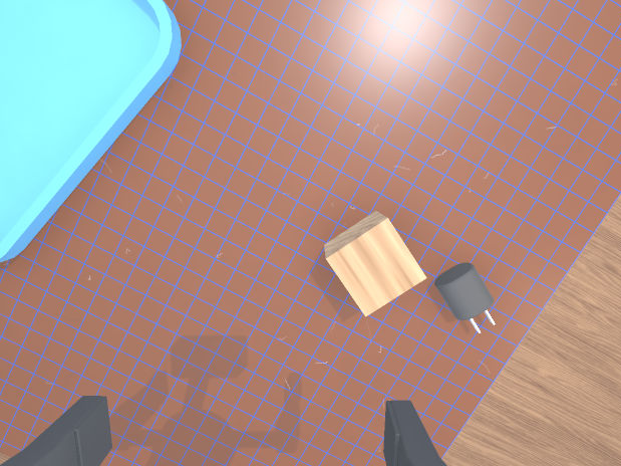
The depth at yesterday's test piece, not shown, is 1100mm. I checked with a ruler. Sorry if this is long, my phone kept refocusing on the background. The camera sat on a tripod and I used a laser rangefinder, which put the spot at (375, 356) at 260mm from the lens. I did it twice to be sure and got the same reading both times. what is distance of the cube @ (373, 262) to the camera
Around 208mm
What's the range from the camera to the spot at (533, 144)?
Around 236mm
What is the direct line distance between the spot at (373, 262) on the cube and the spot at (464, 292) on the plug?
Around 67mm
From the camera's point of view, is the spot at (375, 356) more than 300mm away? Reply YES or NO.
NO
